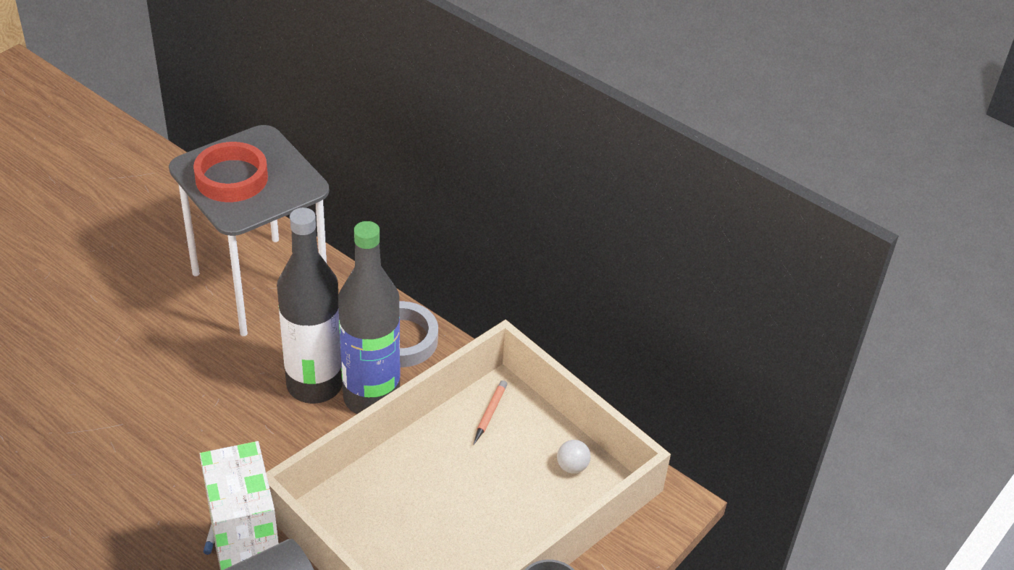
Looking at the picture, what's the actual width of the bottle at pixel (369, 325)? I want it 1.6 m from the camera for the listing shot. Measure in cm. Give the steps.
Depth: about 173.2 cm
Edge pixels: (339, 317), (399, 317)
Span in pixels = 399 - 339 = 60 px
Focal length: about 1400 px
Physical span = depth * span in pixels / focal length = 173.2 * 60 / 1400 = 7.4 cm
